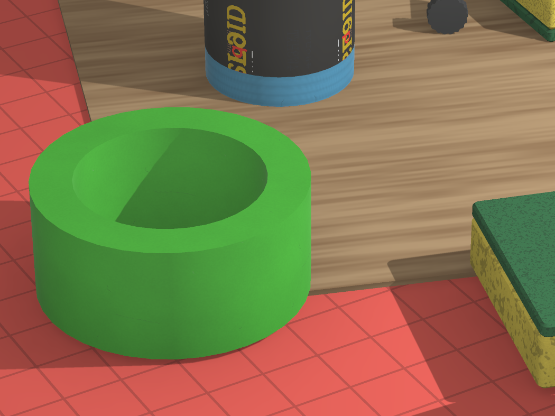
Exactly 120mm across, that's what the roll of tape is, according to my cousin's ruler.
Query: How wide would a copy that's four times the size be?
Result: Going by the figure you gave, it's 480mm.
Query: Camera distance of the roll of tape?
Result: That's 1036mm.
